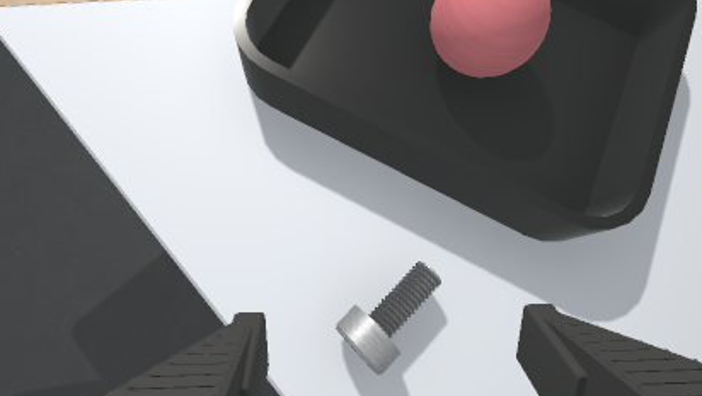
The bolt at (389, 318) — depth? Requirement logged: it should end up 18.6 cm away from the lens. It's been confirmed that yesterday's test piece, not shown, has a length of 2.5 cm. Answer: 20 cm
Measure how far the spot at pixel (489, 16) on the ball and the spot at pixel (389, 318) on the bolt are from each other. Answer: 15.5 cm
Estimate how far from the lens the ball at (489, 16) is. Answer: 20.2 cm
